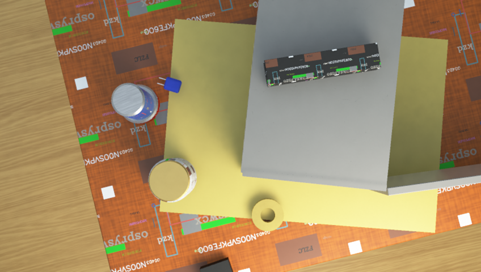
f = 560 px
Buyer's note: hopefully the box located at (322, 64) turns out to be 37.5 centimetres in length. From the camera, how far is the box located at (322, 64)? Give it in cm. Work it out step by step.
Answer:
Physical size: about 20.0 cm
Edges: (265, 73), (379, 55)
Size in the image = sqrt((379 - 265)^2 + (73 - 55)^2) = 115 px
Distance from the camera = focal length * physical size / size in the image = 560 * 20.0 / 115 = 97.4 cm
